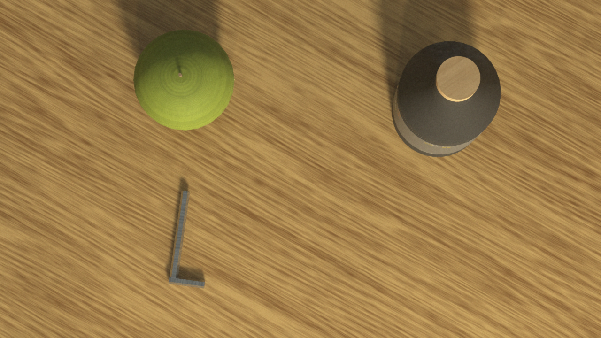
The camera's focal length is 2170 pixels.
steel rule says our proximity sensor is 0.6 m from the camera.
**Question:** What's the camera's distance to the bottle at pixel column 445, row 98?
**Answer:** 1.52 m

